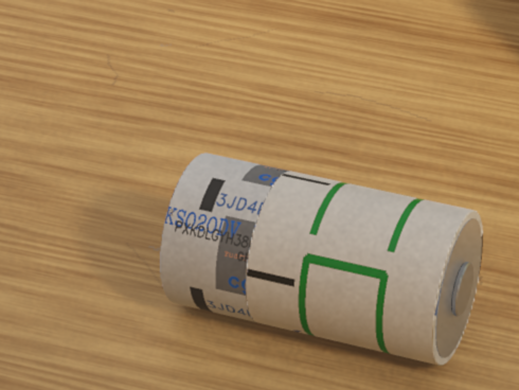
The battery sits 474 mm from the camera.
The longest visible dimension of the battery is 66 mm.
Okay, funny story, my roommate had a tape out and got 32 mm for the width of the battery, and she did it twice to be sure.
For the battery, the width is 32 mm.
